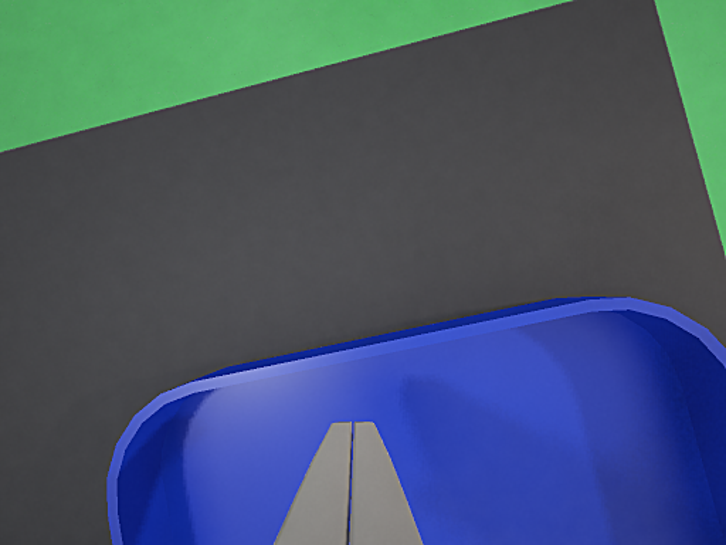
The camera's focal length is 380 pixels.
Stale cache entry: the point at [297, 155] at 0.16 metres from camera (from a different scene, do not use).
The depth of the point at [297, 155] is 0.194 metres.
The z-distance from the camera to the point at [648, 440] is 0.168 metres.
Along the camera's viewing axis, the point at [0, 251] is 0.208 metres out.
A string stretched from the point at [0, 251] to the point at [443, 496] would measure 0.262 metres.
